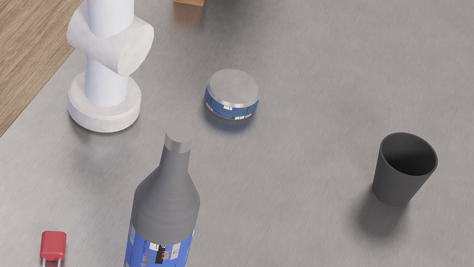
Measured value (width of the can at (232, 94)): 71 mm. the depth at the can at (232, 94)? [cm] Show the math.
Physical size = 7.1 cm (as stated)
Edge pixels: (206, 87), (258, 100)
Apparent size = √((258 - 206)² + (100 - 87)²) = 54 px
Focal length ≈ 900 px
Depth = focal length × physical size / apparent size = 900 × 7.1 / 54 = 118.3 cm
